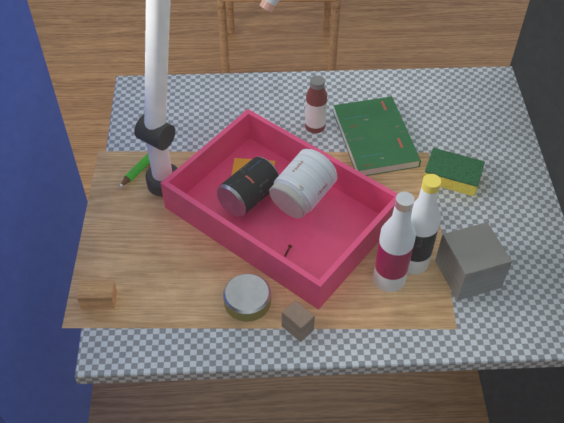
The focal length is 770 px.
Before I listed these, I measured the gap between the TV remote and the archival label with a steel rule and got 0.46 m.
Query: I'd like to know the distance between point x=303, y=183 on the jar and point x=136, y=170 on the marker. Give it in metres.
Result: roughly 0.38 m
